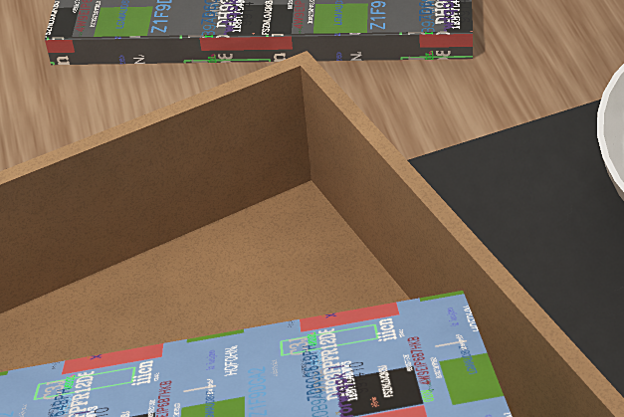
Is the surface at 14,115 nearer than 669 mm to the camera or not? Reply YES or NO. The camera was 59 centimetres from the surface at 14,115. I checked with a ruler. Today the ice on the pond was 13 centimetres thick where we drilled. YES
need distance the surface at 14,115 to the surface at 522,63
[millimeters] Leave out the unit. 202
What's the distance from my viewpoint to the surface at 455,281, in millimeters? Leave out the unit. 461
